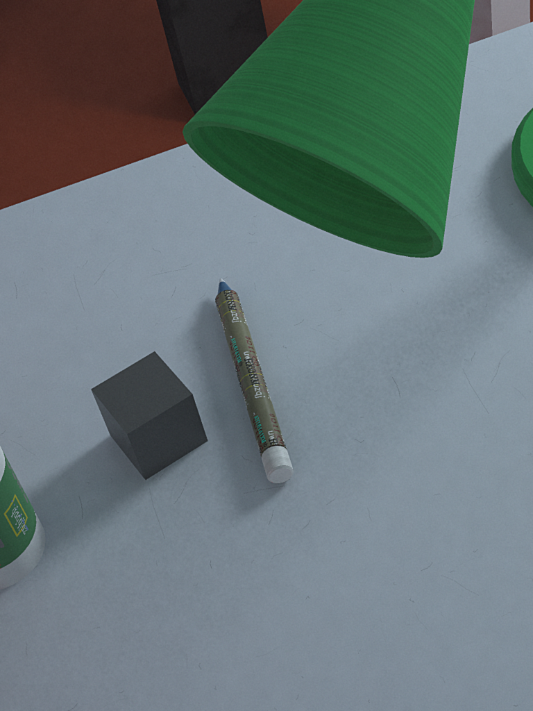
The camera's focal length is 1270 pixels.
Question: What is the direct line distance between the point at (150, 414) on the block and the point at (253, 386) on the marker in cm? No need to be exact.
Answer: 6 centimeters

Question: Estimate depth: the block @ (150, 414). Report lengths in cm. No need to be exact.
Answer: 60 centimeters

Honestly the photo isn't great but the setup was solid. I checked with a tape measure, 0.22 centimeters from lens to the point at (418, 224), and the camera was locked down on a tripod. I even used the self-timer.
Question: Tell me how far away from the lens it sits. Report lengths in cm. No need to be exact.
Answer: That 0.22 centimeters doesn't fit this picture. I'd estimate 44 centimeters.

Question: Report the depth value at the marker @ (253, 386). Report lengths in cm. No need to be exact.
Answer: 63 centimeters

